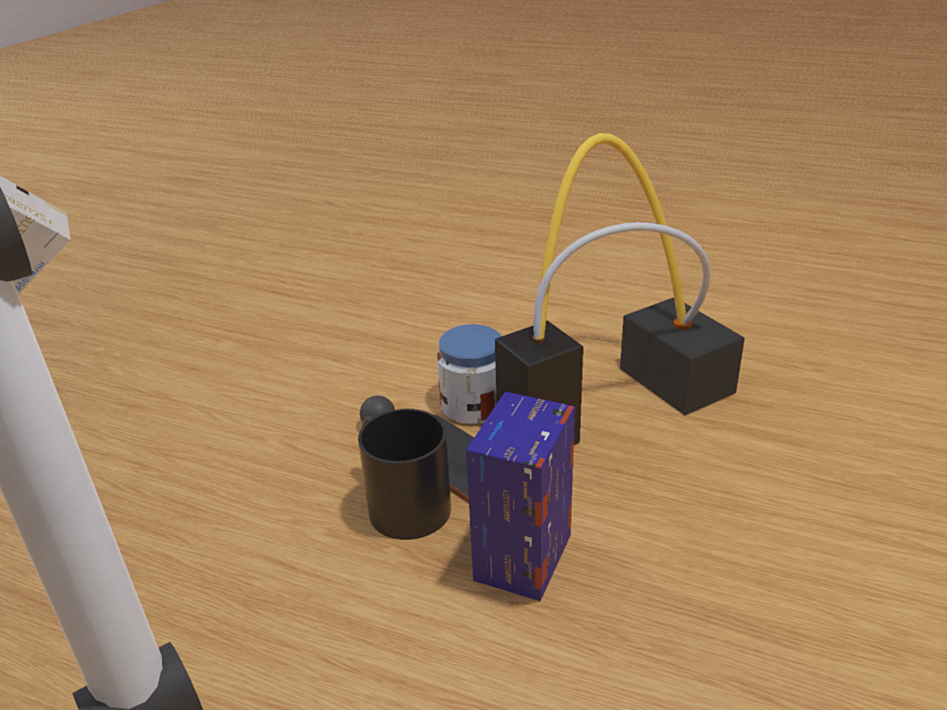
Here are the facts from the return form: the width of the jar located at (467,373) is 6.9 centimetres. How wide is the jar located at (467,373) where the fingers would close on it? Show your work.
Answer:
Actual span ≈ 6.9 cm (given)
There's nothing to calculate: the width is 6.9 cm.
